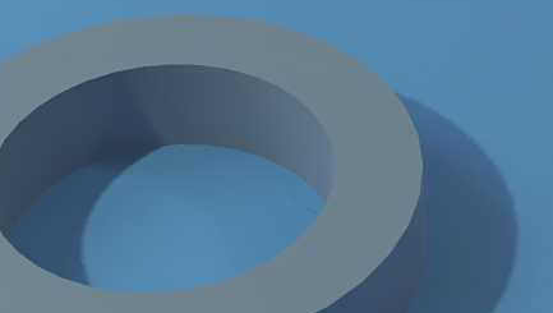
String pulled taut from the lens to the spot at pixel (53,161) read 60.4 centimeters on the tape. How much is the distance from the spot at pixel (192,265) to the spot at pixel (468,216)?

6.3 centimeters

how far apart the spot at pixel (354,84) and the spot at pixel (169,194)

5 centimeters

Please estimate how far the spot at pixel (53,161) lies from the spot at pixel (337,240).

8.5 centimeters

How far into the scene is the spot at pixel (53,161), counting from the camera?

60.4 centimeters

